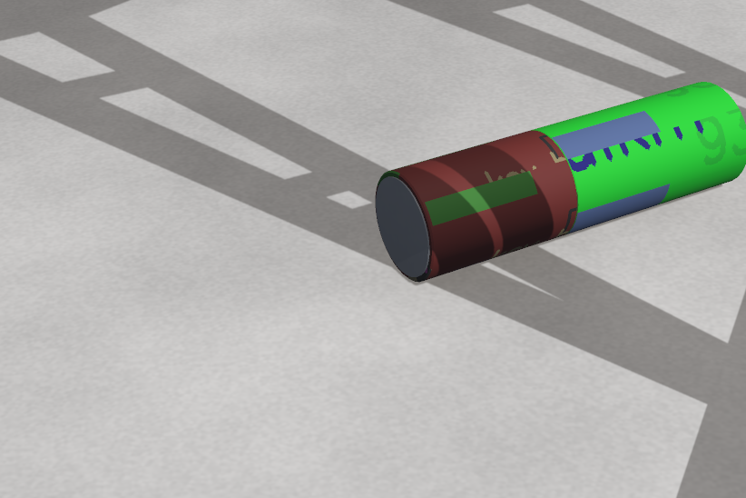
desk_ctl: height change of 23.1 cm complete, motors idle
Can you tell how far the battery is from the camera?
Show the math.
True span ≈ 5.2 cm
Opposite edges: (380, 234), (742, 117)
Span in pixels = √((742 − 380)² + (234 − 117)²) = 380 px
Focal length ≈ 1470 px
Depth = focal length × true span / span in pixels = 1470 × 5.2 / 380 = 20.1 cm
